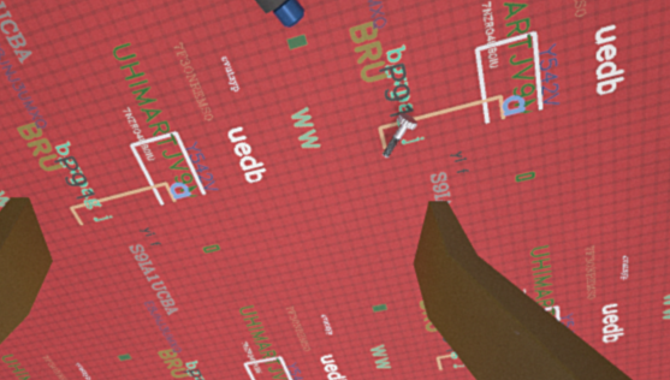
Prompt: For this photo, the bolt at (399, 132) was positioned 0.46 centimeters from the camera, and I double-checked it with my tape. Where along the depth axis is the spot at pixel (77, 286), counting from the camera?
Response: roughly 38.3 centimeters

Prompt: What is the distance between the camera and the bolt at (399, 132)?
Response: That 0.46 centimeters doesn't fit this picture. I'd estimate 31.6 centimeters.

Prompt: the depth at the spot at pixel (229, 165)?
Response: roughly 33.1 centimeters

